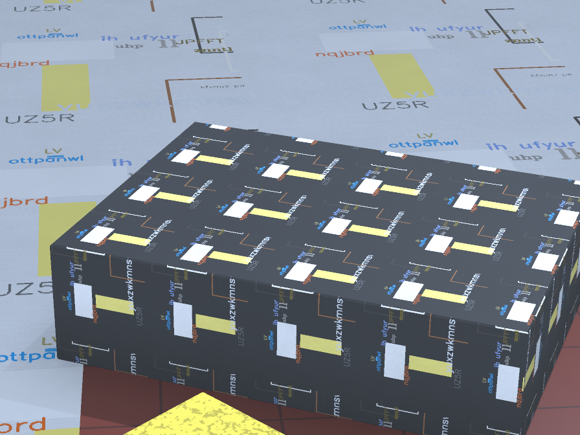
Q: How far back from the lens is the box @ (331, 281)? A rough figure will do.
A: Looks like 67 centimetres.
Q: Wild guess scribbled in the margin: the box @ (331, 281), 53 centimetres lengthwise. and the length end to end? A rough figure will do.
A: Estimated 26 centimetres.
